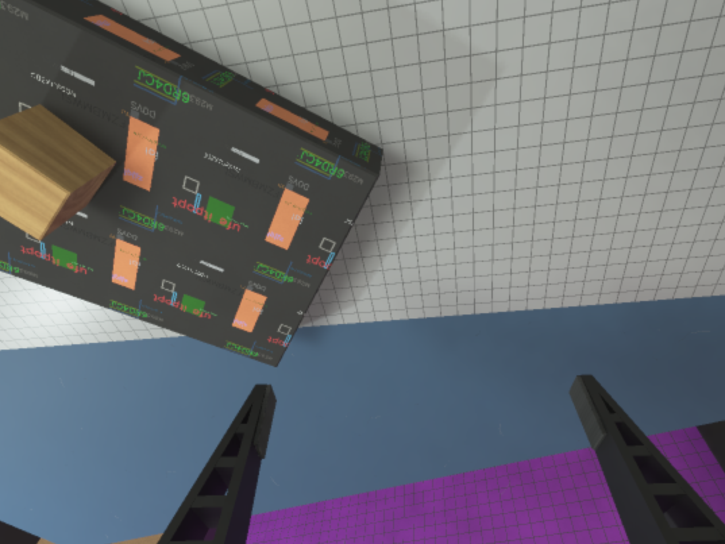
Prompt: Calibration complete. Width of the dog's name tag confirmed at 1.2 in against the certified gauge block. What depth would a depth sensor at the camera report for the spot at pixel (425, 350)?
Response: 8.7 in.

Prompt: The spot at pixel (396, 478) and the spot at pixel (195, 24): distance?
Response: 11.9 in.

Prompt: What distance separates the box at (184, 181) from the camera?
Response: 5.7 in.

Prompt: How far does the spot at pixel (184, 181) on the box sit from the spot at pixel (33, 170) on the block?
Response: 1.6 in.

